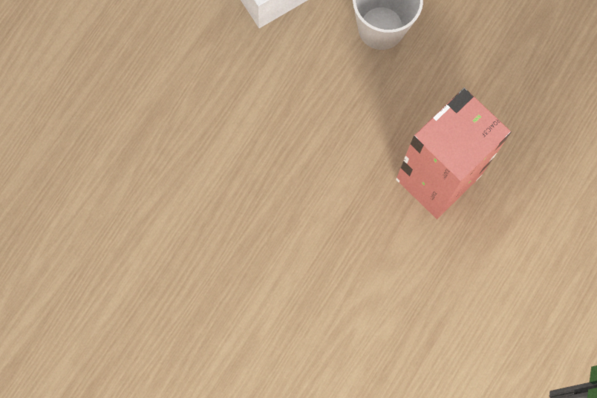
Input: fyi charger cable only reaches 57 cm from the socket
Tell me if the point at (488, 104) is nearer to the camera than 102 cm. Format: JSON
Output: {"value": false}
